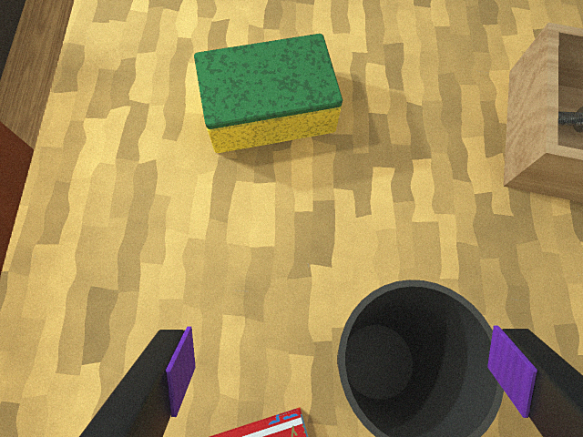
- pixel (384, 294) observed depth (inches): 7
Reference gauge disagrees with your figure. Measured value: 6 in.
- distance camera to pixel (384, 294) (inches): 6
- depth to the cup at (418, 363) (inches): 8
